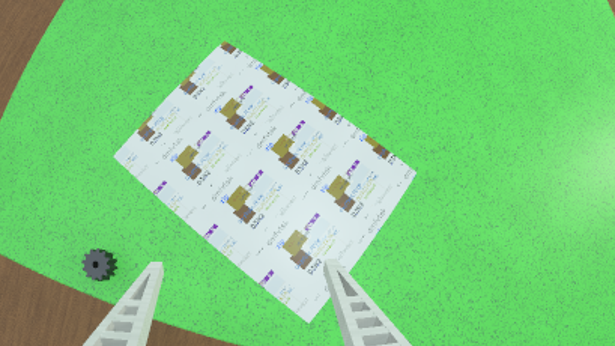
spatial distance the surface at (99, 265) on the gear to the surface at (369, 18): 47.2 cm
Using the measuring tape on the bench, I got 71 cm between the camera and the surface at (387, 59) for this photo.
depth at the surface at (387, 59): 71 cm
